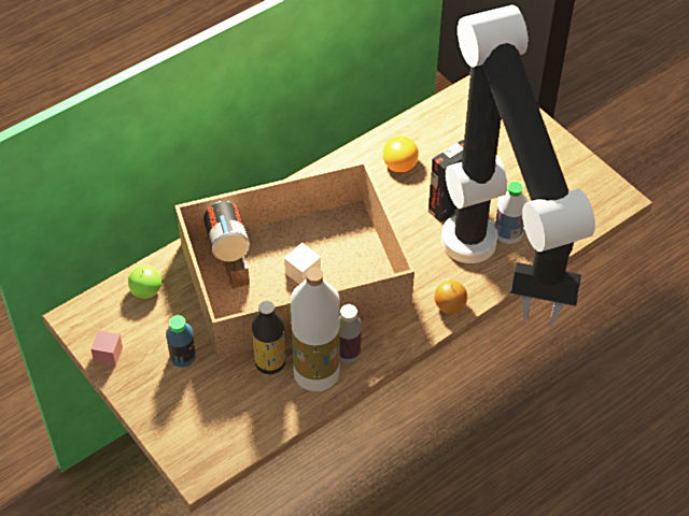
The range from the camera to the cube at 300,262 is 268 centimeters.
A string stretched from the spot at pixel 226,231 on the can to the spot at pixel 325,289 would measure 33 centimeters.
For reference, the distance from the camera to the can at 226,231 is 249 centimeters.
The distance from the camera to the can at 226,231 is 249 centimeters.
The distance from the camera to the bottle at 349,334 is 240 centimeters.
